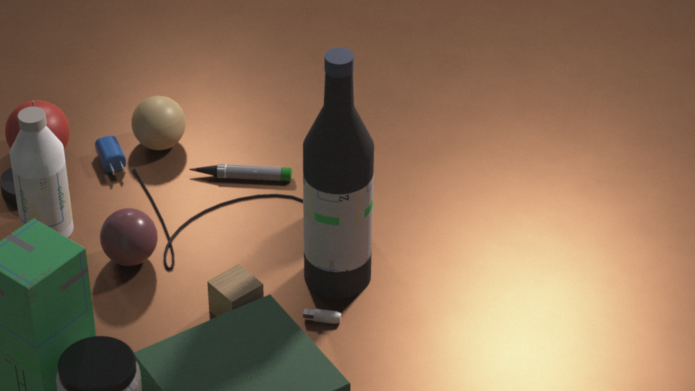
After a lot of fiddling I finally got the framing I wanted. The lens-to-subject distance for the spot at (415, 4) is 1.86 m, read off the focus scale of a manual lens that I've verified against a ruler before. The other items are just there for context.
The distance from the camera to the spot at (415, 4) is 1.86 m.
